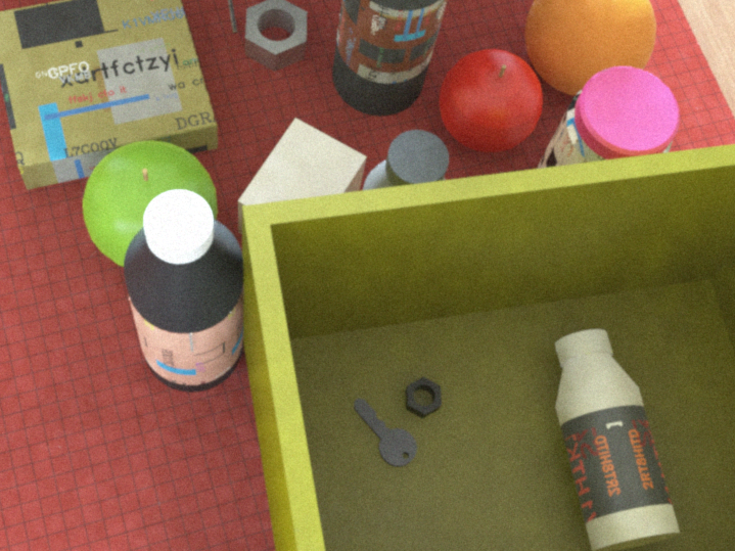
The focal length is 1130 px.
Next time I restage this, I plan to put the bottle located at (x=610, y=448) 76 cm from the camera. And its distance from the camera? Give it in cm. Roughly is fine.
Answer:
61 cm or so.
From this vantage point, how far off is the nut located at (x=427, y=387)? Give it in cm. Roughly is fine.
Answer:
Its depth is about 65 cm.
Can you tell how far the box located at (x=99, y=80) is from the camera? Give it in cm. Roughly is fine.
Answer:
68 cm or so.
